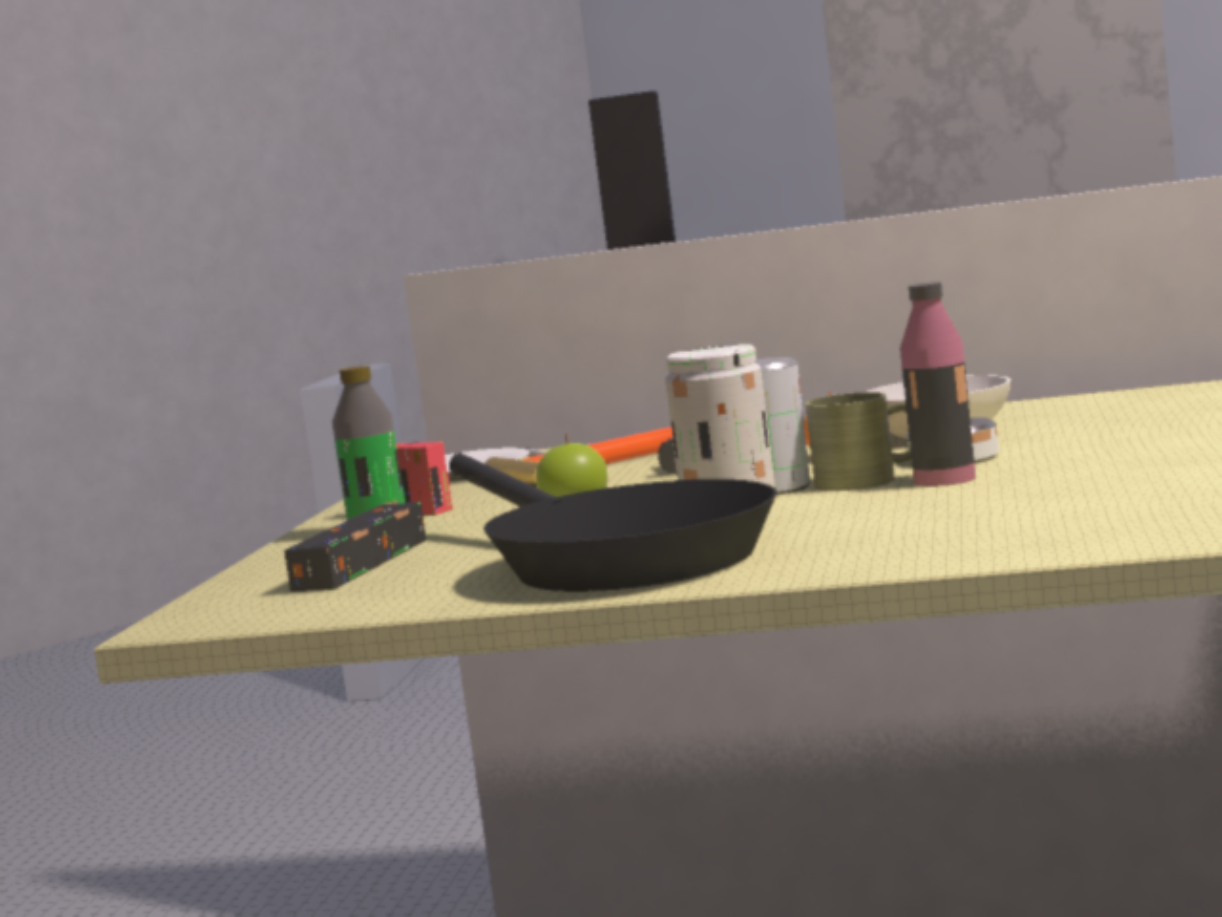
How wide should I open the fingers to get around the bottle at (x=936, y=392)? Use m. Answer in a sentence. I'd put it at 0.05 m.
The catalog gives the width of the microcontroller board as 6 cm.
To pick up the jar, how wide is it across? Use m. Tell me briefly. 0.09 m, roughly.
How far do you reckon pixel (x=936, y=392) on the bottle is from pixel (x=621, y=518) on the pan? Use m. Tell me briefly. Around 0.31 m.
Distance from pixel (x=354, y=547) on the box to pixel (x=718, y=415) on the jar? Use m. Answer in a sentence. I'd say 0.34 m.
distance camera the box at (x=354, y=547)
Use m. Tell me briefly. Estimated at 1.63 m.
